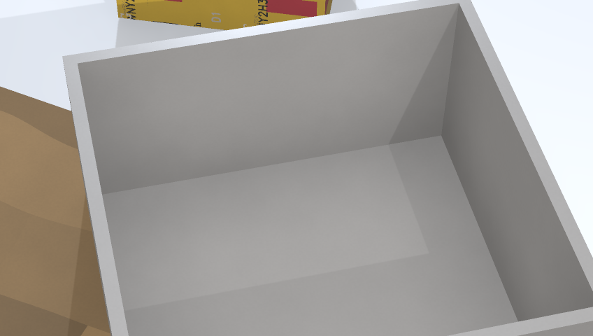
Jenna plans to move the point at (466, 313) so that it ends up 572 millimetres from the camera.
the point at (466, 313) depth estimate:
478 millimetres
